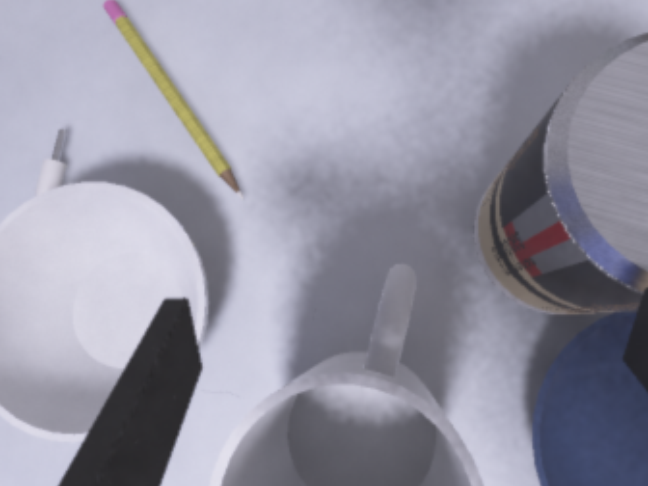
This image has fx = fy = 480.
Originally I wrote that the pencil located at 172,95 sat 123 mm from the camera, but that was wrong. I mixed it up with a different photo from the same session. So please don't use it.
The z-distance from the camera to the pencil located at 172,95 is 252 mm.
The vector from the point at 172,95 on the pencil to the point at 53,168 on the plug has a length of 71 mm.
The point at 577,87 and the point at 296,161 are 145 mm apart.
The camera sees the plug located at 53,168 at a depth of 251 mm.
